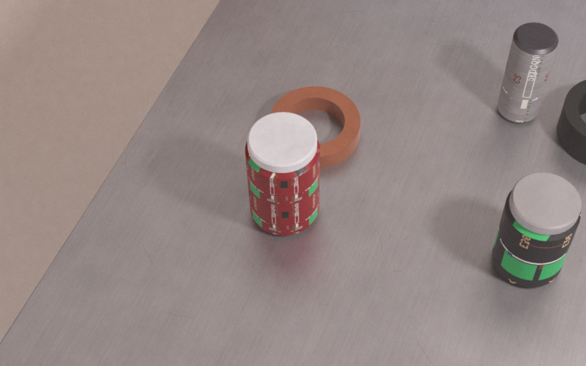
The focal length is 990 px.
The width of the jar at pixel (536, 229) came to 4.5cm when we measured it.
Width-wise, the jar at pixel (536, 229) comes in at 4.5cm.
